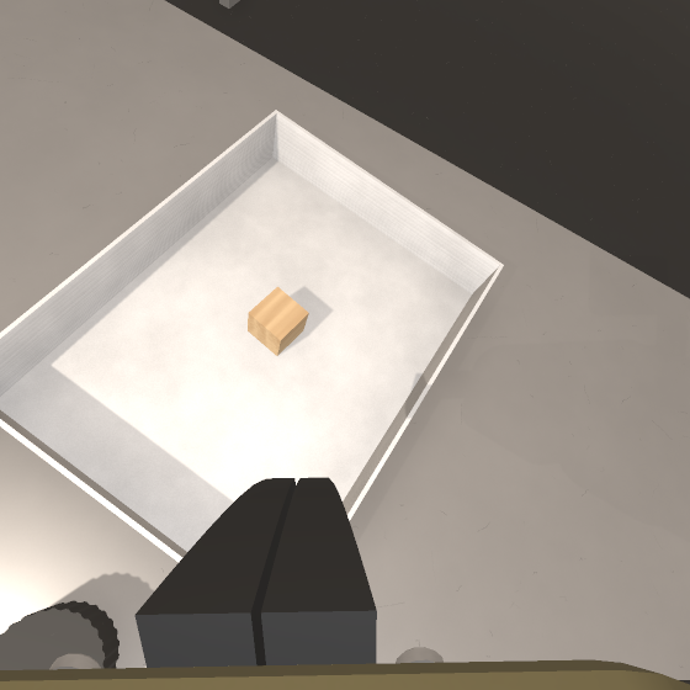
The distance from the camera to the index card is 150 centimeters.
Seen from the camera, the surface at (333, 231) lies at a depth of 34.7 centimeters.
